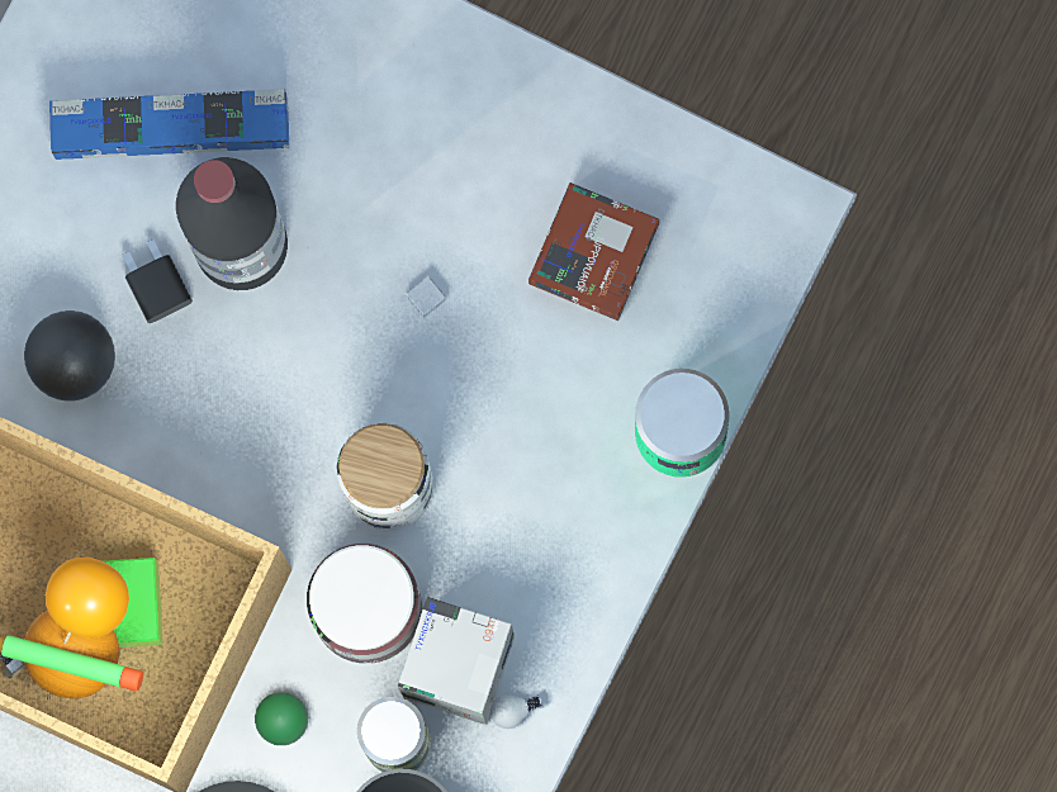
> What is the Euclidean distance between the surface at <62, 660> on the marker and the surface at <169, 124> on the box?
They're about 1.5 ft apart.
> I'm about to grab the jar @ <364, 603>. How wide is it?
I'd estimate 0.3 ft.
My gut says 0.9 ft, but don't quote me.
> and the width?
The jar @ <364, 603>: about 0.3 ft.
